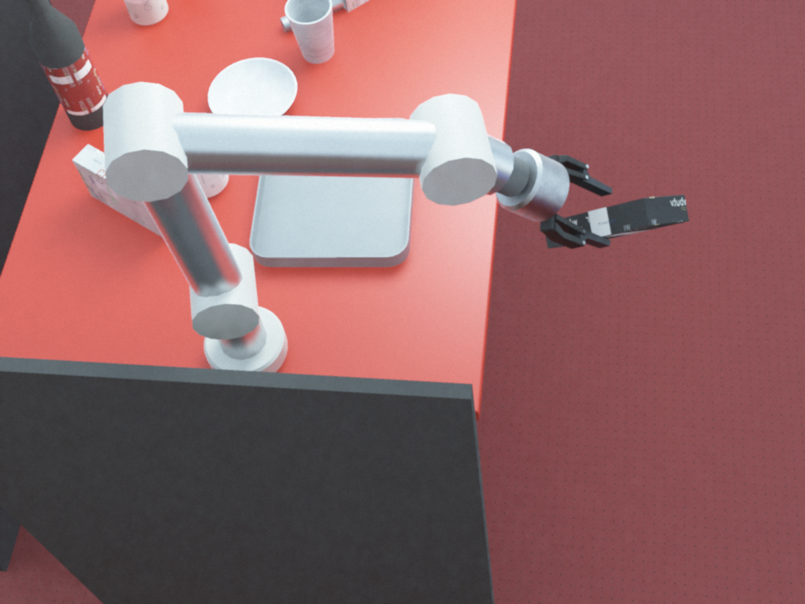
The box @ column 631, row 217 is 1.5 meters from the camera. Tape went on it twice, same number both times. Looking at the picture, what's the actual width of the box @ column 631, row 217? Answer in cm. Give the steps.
Distance ≈ 150.0 cm (your figure)
Opposite edges: (623, 203), (630, 233)
Size in pixels = √((630 - 623)² + (233 - 203)²) = 31 px
Focal length ≈ 1170 px
Physical size = distance · size in pixels / focal length = 150.0 · 31 / 1170 = 4.0 cm
